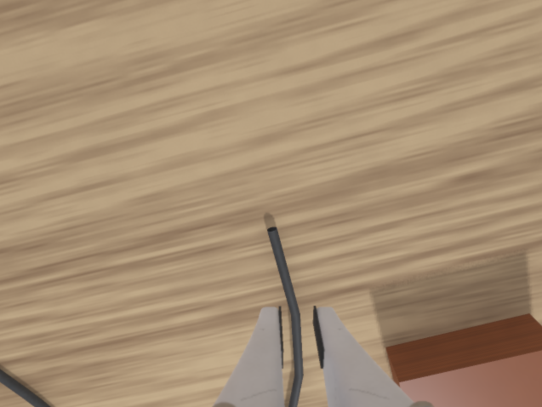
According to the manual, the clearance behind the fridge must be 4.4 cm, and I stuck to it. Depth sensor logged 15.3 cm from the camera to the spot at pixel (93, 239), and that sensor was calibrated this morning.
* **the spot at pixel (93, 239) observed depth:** 15.3 cm
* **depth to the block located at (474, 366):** 15 cm
